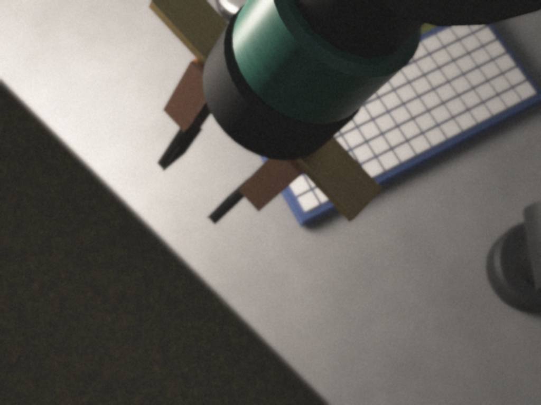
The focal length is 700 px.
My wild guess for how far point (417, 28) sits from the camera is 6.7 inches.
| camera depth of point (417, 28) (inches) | 9.3 |
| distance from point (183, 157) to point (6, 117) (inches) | 45.6 |
